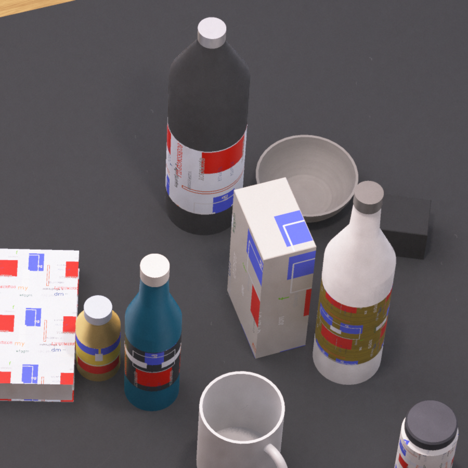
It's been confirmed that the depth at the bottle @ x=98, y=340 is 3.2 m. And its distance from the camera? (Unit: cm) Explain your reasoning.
Distance ≈ 320.0 cm (from the question)
There's nothing to calculate: the depth is 320.0 cm.
